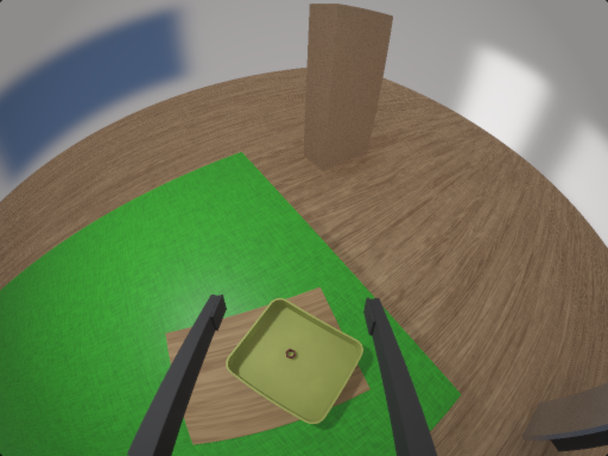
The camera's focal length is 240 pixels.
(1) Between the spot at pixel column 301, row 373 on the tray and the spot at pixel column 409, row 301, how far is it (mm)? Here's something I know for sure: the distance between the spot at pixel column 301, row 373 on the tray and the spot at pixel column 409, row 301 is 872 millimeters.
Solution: 872 millimeters
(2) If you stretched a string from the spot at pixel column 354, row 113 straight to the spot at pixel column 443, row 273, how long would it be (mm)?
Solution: 1094 millimeters
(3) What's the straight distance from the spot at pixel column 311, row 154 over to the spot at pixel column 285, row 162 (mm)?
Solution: 194 millimeters
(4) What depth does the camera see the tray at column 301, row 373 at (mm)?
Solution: 291 millimeters
